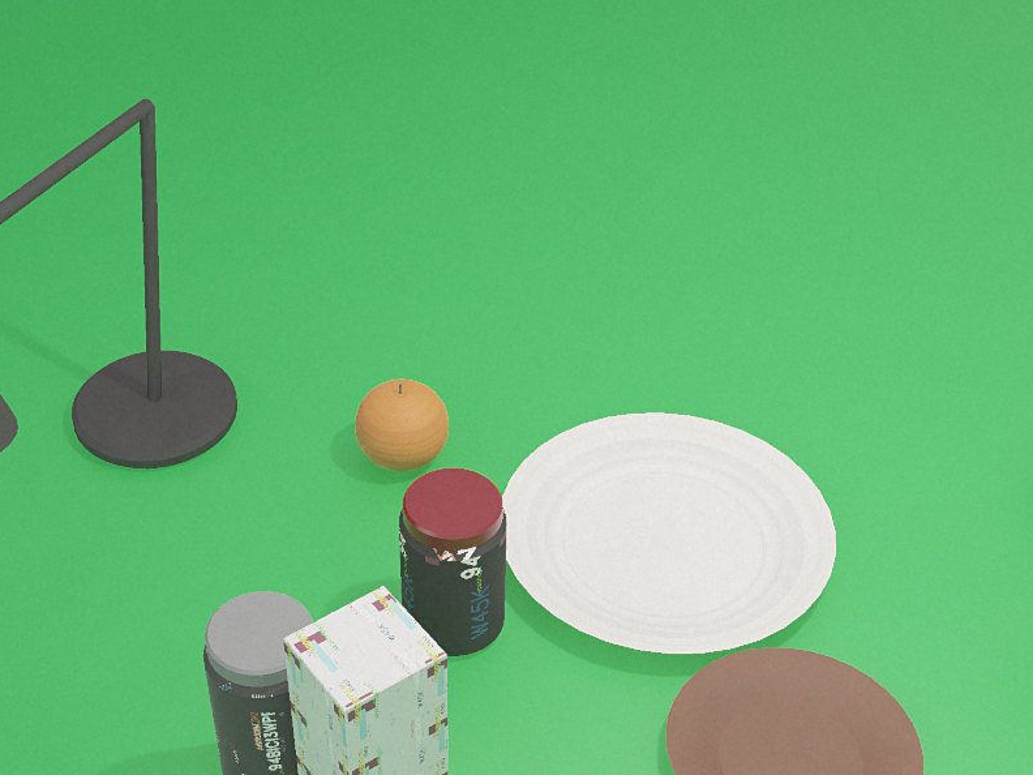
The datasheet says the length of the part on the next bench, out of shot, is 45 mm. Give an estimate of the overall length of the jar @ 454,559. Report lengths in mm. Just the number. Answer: 136
